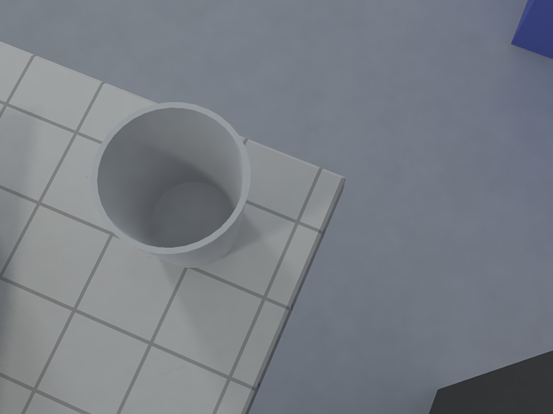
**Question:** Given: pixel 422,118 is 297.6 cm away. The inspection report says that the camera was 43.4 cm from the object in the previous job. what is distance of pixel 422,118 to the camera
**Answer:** 297.6 cm

